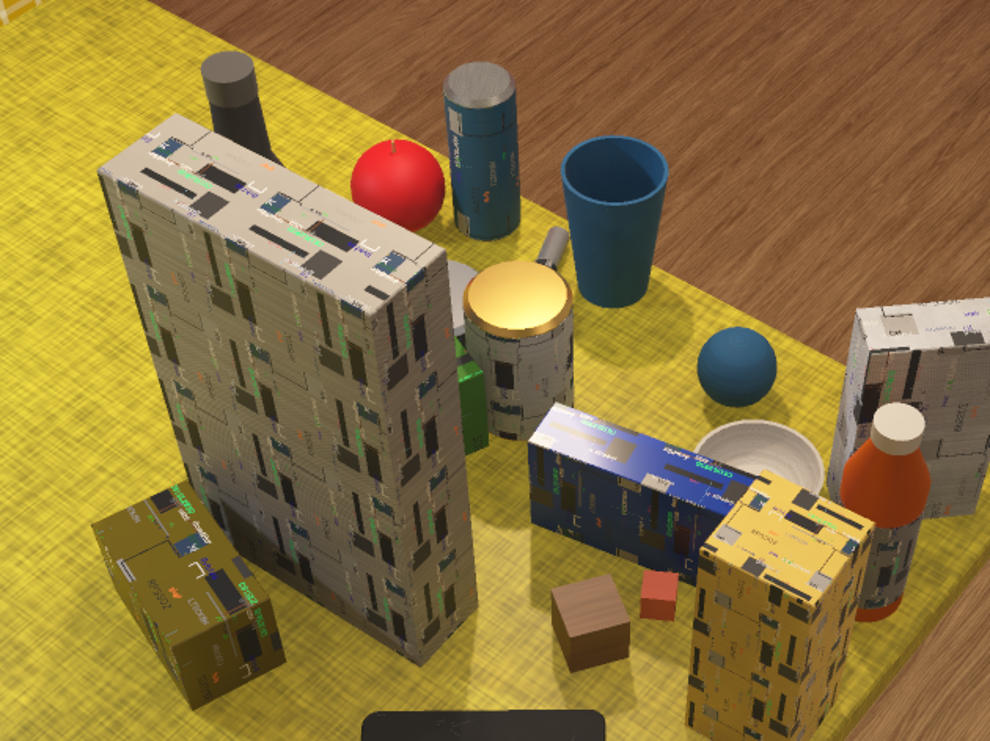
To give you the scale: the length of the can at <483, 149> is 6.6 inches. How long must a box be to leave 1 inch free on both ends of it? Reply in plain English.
It works out to 8.6 inches.
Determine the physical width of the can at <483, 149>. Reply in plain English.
2.5 inches
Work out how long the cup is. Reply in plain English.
It's 6 inches long.
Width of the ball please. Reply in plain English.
2.6 inches
